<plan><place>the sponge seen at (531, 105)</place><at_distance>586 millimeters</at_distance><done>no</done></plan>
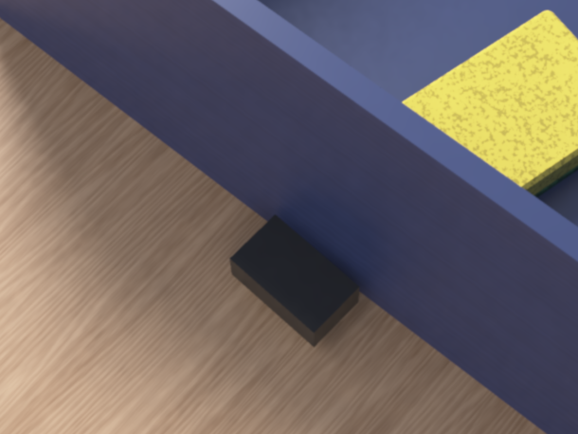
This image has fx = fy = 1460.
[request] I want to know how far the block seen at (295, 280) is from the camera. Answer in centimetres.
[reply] Depth: 64.2 cm.
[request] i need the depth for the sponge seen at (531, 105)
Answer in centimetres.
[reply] Estimated at 66.6 cm.
